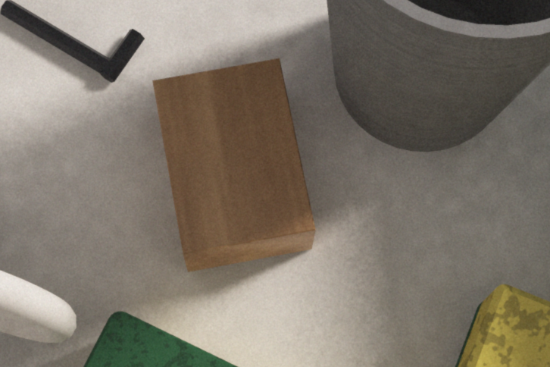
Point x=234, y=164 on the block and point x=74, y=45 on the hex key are 0.071 m apart.
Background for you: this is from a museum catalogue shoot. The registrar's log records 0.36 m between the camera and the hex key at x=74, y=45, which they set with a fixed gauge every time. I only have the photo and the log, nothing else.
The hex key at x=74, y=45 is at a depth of 0.36 m.
